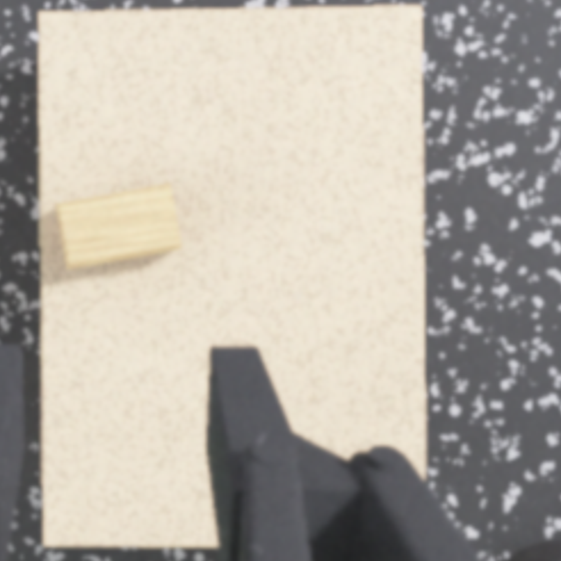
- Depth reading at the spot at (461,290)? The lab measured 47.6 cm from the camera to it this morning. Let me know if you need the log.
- 47.6 cm
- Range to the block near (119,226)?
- 35.8 cm
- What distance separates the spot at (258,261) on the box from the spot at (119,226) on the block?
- 5.4 cm
